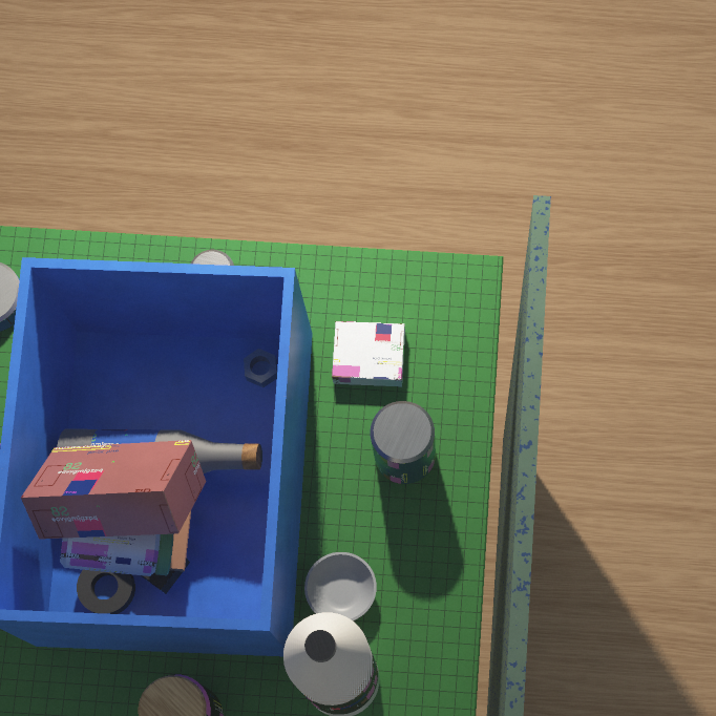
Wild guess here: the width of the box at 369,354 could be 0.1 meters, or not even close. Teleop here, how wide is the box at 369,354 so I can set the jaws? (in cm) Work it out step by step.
Distance ≈ 187.3 cm
Edges: (334, 352), (403, 355)
Size in the image = √((403 - 334)² + (355 - 352)²) = 69 px
Focal length ≈ 1550 px
True size = distance × size in the image / focal length = 187.3 × 69 / 1550 = 8.3 cm
